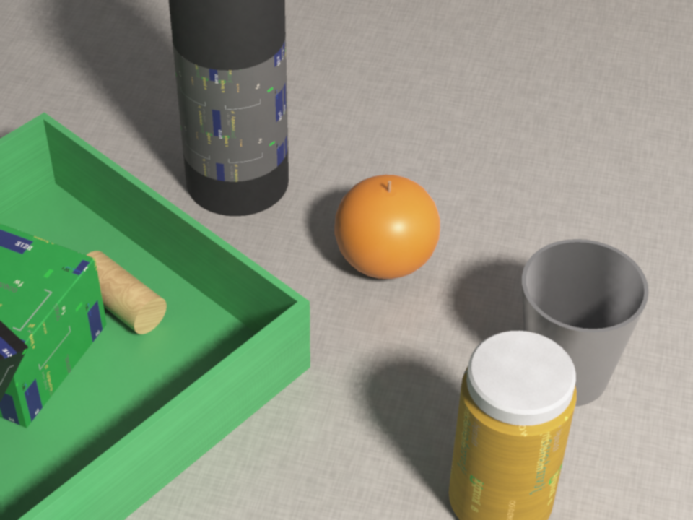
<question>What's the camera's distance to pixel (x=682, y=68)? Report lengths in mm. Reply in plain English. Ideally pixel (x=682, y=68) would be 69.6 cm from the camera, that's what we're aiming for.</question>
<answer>Around 1305 millimeters.</answer>
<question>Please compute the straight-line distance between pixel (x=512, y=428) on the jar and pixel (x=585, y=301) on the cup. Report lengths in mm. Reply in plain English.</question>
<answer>Roughly 210 millimeters.</answer>
